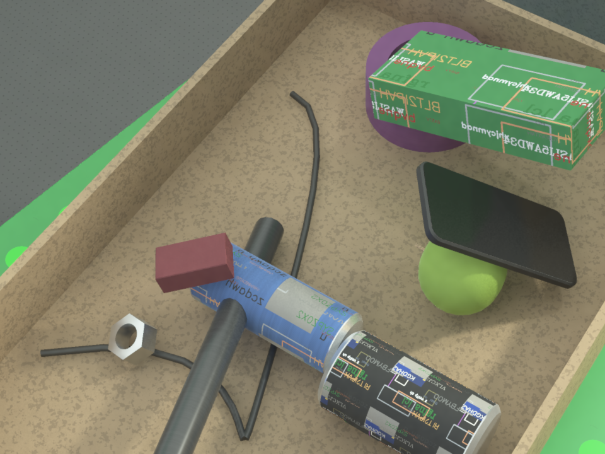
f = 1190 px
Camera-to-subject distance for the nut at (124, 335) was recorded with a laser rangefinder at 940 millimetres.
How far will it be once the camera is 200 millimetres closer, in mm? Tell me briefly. That comes to 740 millimetres.
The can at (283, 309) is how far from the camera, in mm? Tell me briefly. Along the camera's viewing axis, the can at (283, 309) is 901 millimetres out.
